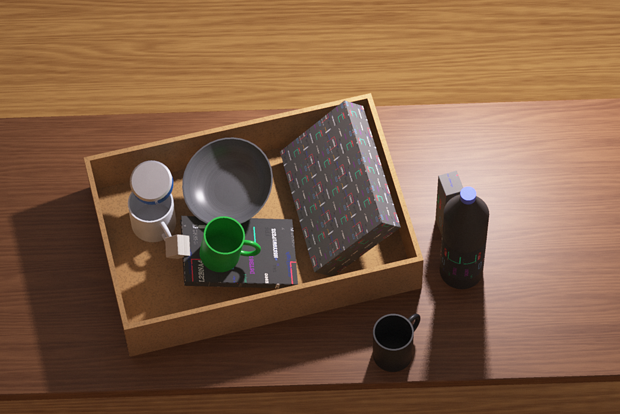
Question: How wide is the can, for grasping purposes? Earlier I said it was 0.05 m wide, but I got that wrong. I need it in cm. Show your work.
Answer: Depth: about 439.6 cm
Opposite edges: (132, 192), (170, 173)
Apparent size = sqrt((170 - 132)^2 + (192 - 173)^2) = 42 px
Focal length: about 2190 px
True size = depth * apparent size / focal length = 439.6 * 42 / 2190 = 8.4 cm
